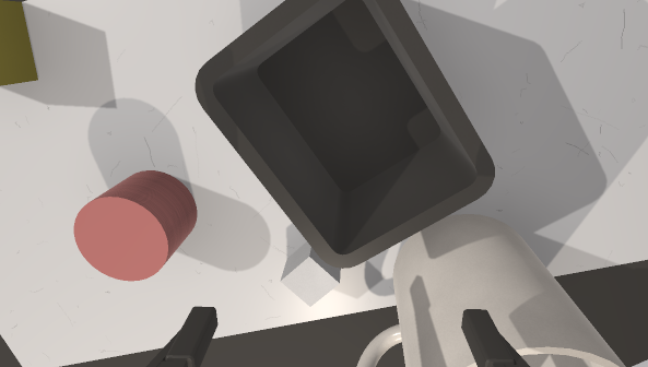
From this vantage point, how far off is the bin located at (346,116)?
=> 8.5 inches
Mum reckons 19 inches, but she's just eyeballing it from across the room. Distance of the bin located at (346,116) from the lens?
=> 8.5 inches
